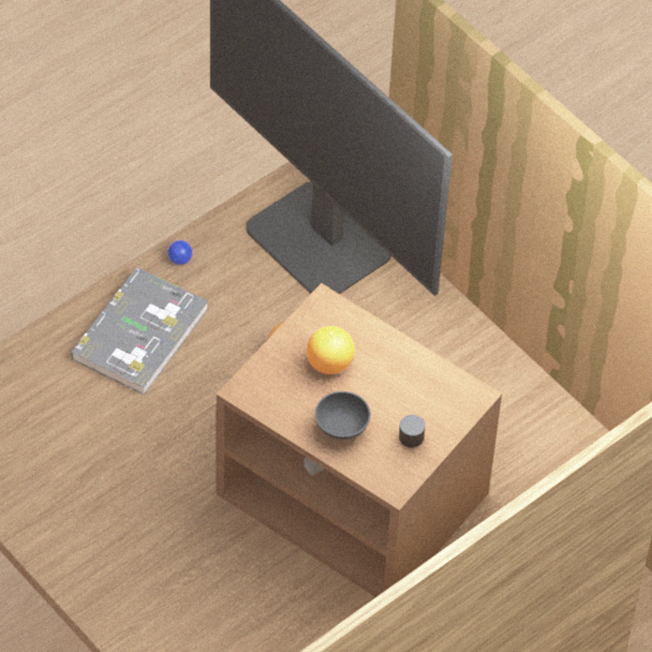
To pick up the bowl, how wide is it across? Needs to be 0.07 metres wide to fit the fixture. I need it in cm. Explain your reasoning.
Depth ≈ 479.4 cm
Opposite edges: (315, 414), (370, 414)
Size in pixels = 370 - 315 = 55 px
Focal length ≈ 3110 px
Actual size = depth · size in pixels / focal length = 479.4 · 55 / 3110 = 8.5 cm
